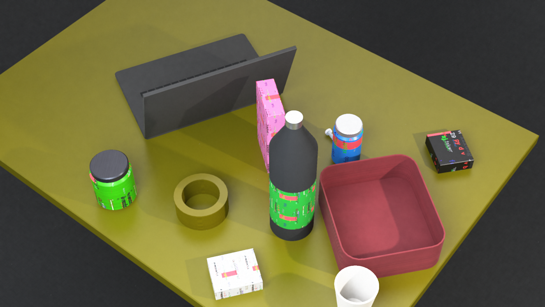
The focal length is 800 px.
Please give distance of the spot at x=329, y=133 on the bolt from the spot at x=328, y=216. Close to 0.8ft.
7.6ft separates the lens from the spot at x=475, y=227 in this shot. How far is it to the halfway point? That comes to 3.8ft.
